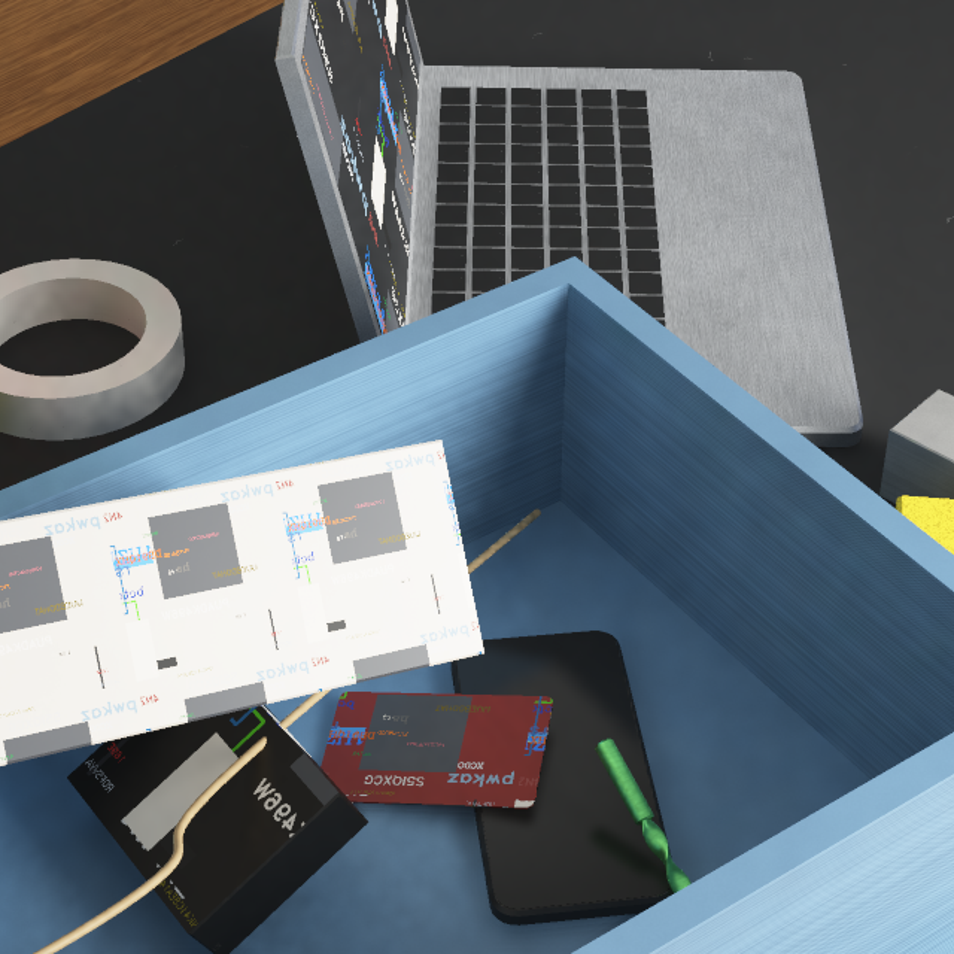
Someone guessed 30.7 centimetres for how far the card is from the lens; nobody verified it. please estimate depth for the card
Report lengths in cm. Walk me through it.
Actual size ≈ 8.5 cm
Edges: (327, 745), (543, 752)
Apparent size = √((543 − 327)² + (752 − 745)²) = 216 px
Focal length ≈ 2370 px
Depth = focal length × actual size ÷ apparent size = 2370 × 8.5 ÷ 216 = 93.3 cm
